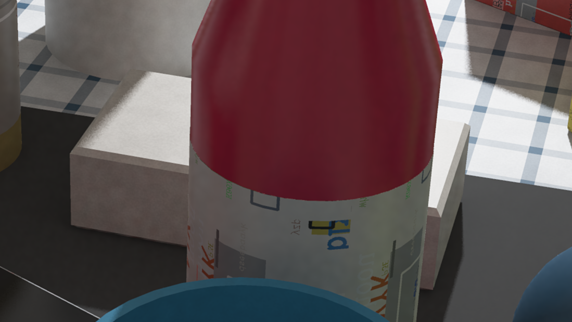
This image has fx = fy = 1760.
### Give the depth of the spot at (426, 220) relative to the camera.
Somewhere near 0.436 m.

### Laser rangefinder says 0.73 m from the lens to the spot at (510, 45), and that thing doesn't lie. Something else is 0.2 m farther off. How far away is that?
That comes to 0.93 m.

